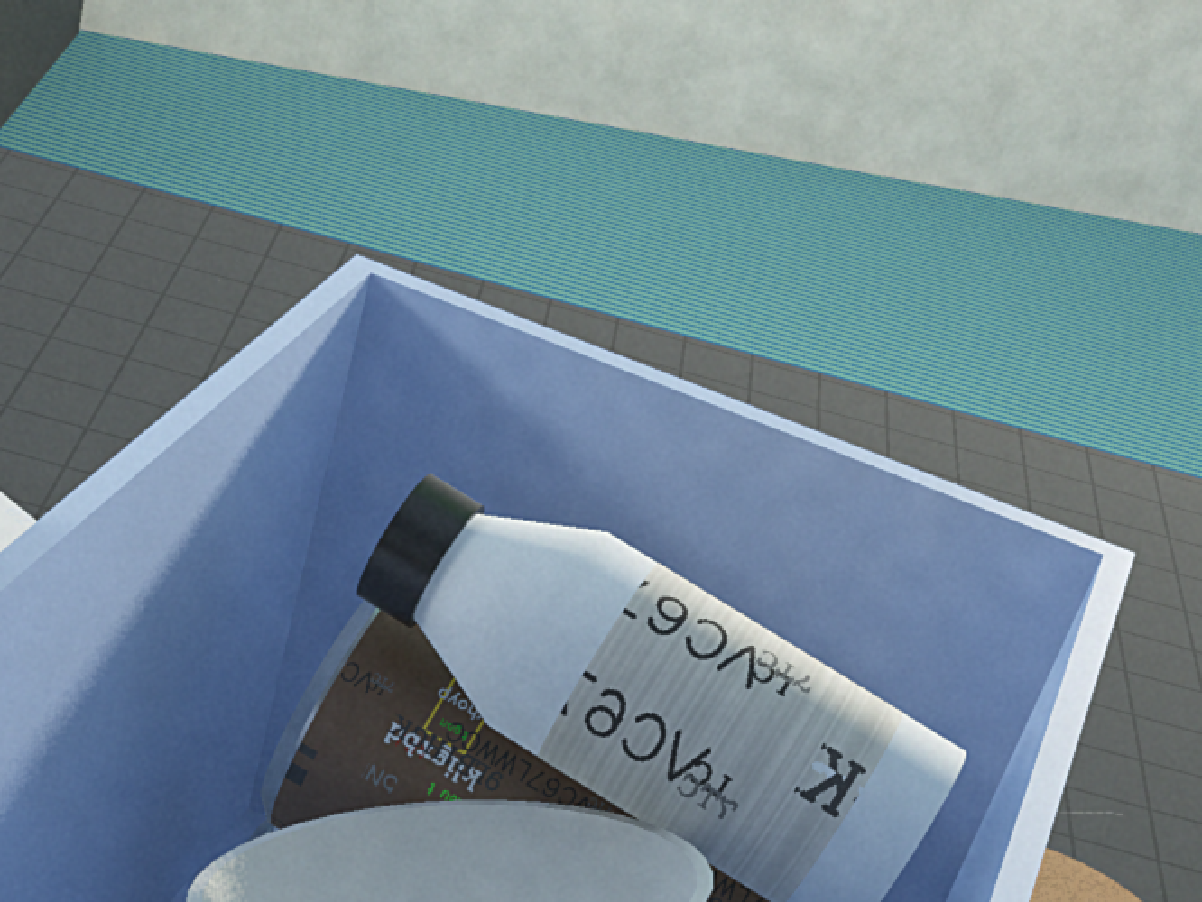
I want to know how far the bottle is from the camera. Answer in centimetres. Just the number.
48.7

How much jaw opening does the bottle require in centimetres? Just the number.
4.6

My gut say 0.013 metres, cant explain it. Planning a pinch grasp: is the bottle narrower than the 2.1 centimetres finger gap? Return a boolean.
false

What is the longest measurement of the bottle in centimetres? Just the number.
12.4

